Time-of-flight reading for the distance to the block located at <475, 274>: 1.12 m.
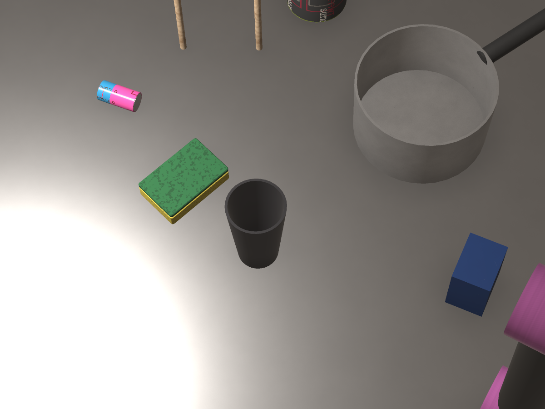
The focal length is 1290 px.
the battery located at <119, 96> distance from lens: 1.25 m.
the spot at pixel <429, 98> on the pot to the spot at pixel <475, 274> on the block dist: 0.22 m.
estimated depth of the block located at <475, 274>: 1.12 m.
